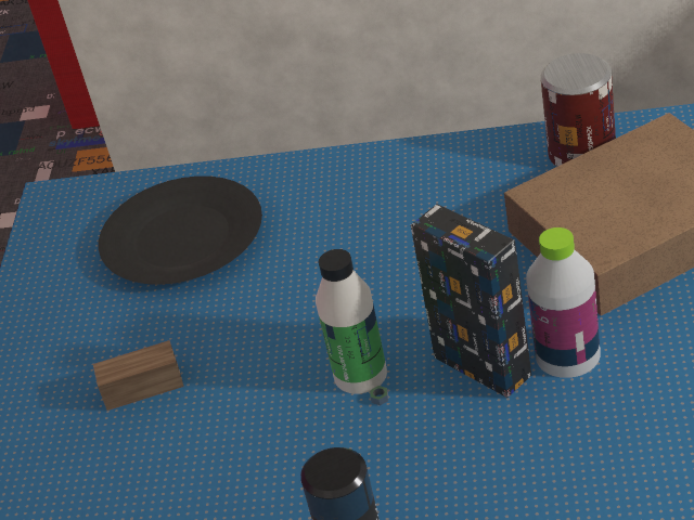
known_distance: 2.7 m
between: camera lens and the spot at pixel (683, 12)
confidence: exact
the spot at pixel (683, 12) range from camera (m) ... 2.7
